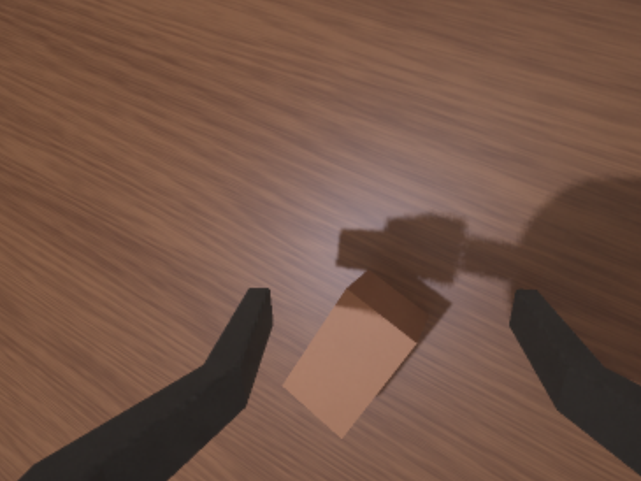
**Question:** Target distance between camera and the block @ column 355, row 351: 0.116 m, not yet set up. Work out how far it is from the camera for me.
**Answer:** 0.124 m

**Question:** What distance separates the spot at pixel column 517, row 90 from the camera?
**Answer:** 0.106 m

